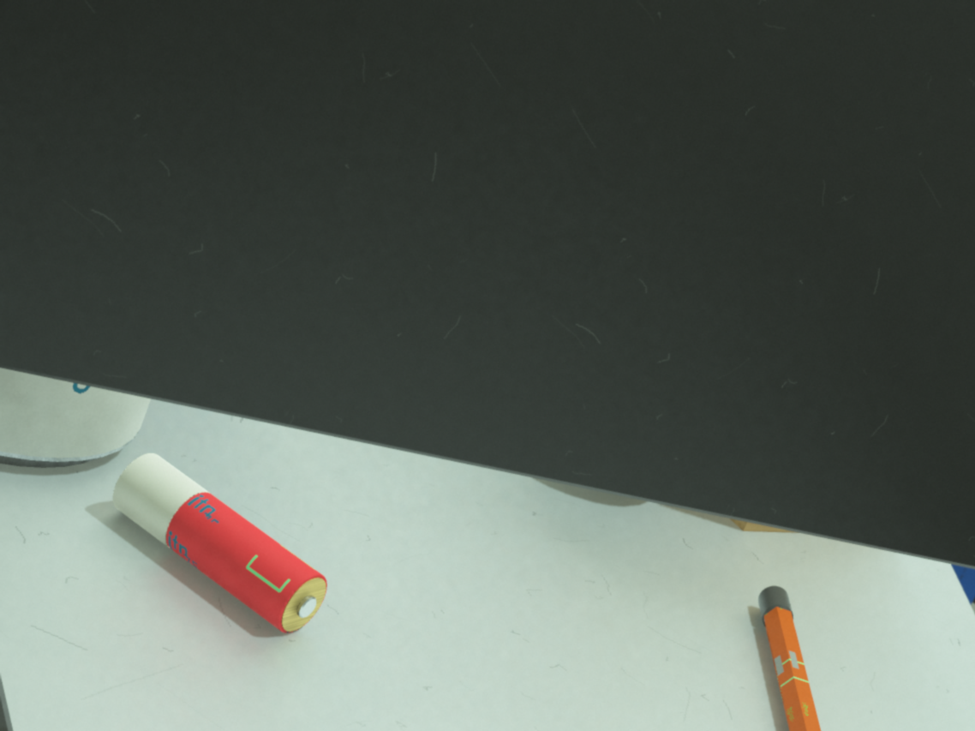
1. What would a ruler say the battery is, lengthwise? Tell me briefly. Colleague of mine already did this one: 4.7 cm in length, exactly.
4.7 cm.
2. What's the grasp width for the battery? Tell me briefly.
1.3 cm
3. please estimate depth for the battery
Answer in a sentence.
The camera is 49.2 cm from the battery.
